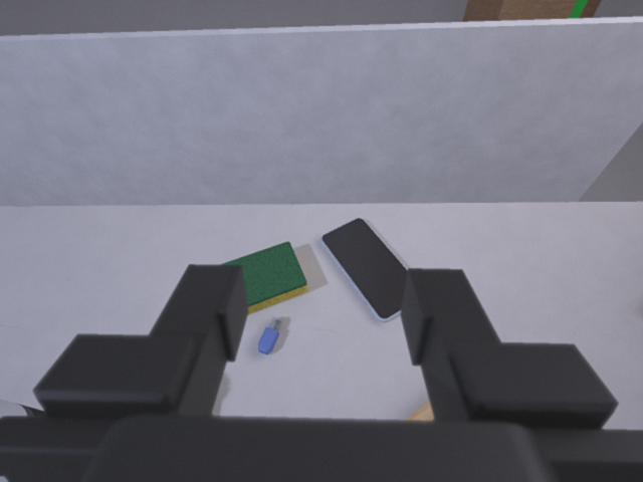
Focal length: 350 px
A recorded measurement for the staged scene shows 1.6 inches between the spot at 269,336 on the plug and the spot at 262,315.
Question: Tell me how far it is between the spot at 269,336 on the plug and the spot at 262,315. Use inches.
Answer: 1.6 inches

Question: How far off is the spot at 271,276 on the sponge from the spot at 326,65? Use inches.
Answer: 19.8 inches

